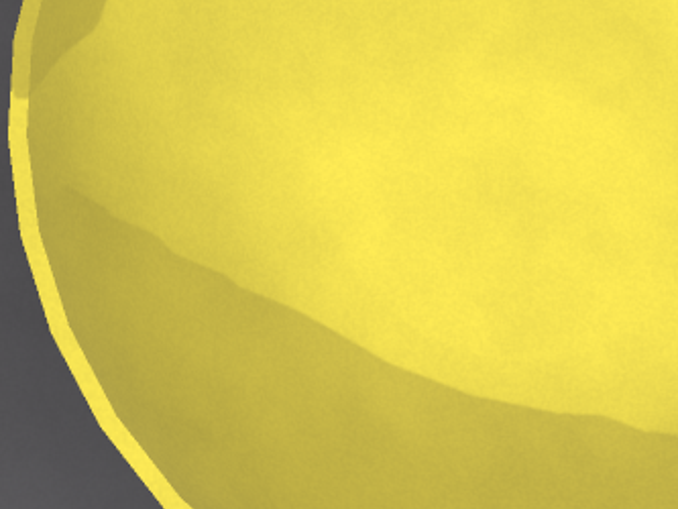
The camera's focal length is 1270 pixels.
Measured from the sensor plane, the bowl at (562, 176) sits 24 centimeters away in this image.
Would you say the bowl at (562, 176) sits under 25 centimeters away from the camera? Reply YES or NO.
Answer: YES
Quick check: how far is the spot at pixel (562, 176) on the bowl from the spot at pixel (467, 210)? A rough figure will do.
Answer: Around 2 centimeters
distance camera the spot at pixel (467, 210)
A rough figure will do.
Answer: Around 24 centimeters
